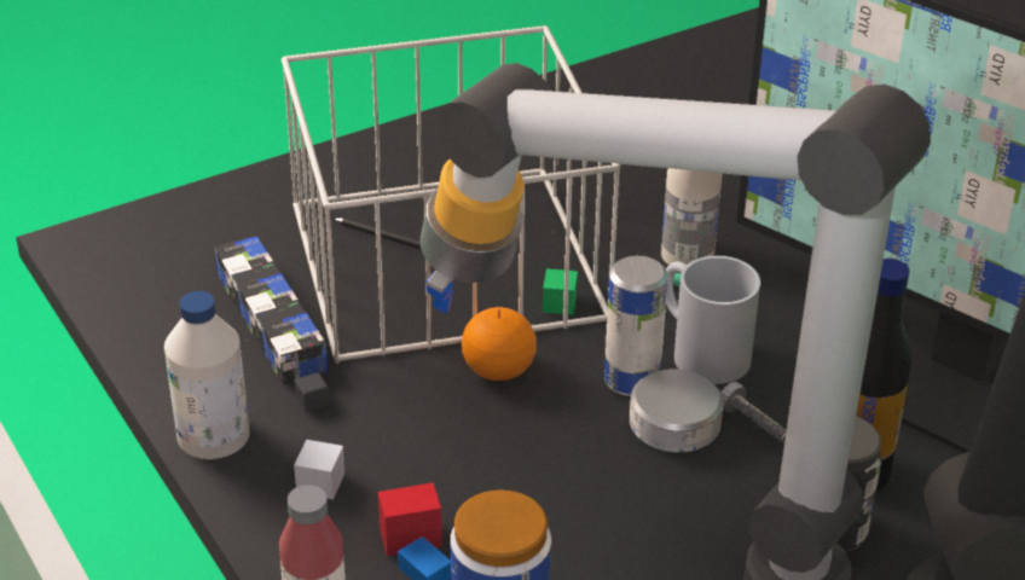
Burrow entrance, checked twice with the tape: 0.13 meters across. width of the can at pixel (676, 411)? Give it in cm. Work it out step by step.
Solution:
Distance ≈ 167.8 cm
Opposite edges: (630, 410), (722, 410)
Size in the image = 722 − 630 = 92 px
Focal length ≈ 1840 px
True size = distance × size in the image ÷ focal length = 167.8 × 92 ÷ 1840 = 8.4 cm
